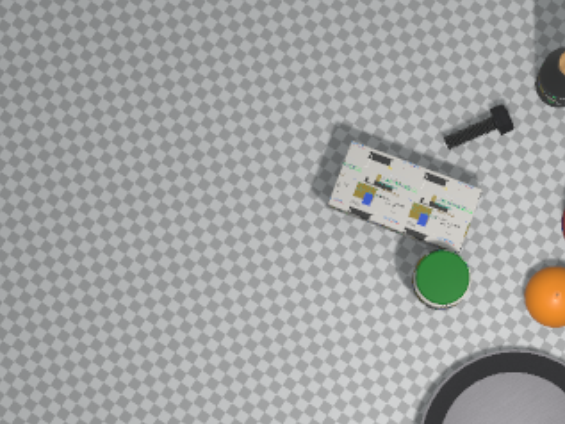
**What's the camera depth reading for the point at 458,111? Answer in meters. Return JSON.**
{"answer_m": 4.06}

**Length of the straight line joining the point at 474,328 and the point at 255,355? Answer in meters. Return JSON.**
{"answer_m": 0.28}

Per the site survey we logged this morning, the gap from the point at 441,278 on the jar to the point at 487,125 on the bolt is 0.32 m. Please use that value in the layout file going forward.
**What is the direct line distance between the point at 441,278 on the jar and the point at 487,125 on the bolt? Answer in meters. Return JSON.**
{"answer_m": 0.32}

